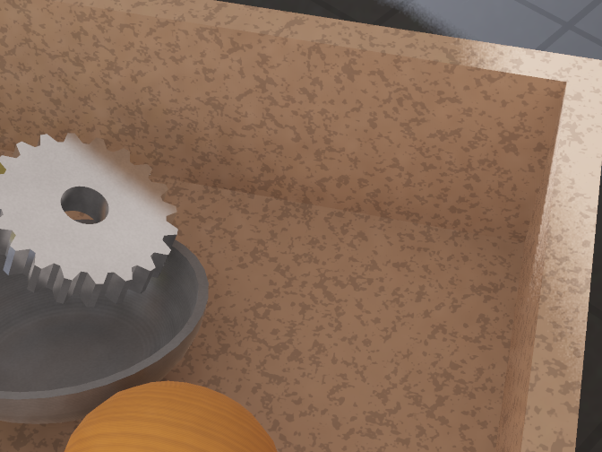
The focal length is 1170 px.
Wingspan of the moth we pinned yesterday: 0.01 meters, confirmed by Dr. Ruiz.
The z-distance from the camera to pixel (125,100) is 0.39 meters.
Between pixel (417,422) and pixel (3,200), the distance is 0.14 meters.
